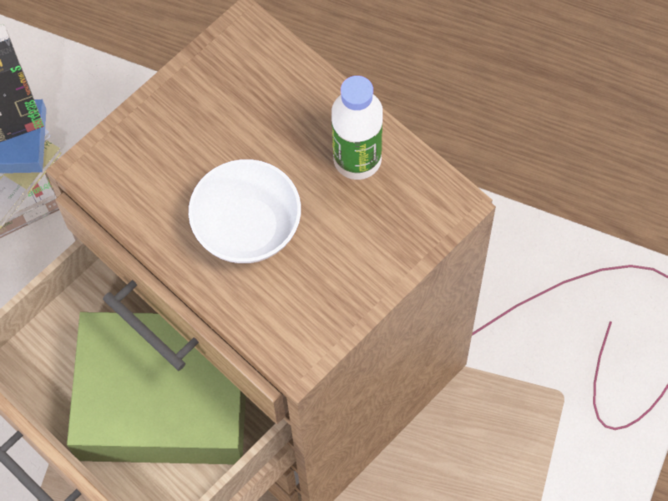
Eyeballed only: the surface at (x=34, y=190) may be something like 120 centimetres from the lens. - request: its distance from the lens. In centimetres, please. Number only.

211

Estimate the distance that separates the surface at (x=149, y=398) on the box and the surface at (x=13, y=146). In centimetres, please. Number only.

57

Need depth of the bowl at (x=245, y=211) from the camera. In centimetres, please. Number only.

158

